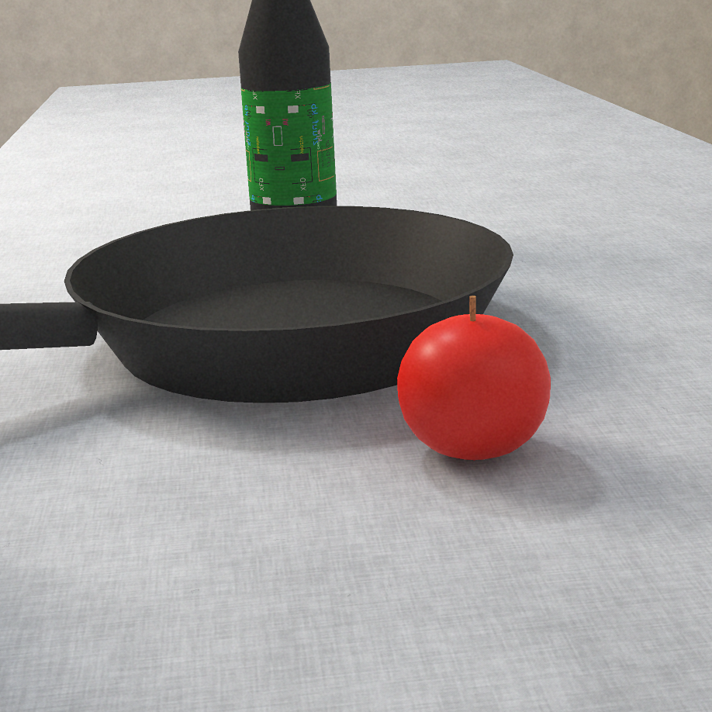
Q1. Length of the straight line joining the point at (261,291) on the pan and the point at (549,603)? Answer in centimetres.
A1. roughly 36.8 cm

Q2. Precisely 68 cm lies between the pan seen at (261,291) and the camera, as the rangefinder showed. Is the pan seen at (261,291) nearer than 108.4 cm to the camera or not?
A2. yep

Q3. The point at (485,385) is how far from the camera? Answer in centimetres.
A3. roughly 43.2 cm

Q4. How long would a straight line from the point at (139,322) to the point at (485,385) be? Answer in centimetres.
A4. roughly 16.7 cm

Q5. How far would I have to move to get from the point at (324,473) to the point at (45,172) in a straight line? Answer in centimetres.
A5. roughly 72 cm

